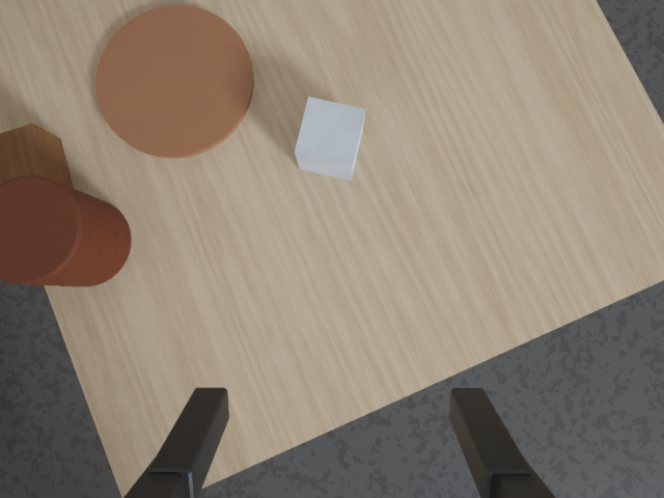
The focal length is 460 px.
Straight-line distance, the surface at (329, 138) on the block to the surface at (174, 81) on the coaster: 104 millimeters.
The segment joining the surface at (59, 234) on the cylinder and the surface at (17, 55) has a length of 143 millimeters.
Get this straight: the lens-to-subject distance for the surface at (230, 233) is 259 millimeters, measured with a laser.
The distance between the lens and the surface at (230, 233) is 259 millimeters.
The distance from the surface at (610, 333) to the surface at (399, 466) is 136 millimeters.
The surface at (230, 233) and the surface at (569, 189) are 193 millimeters apart.
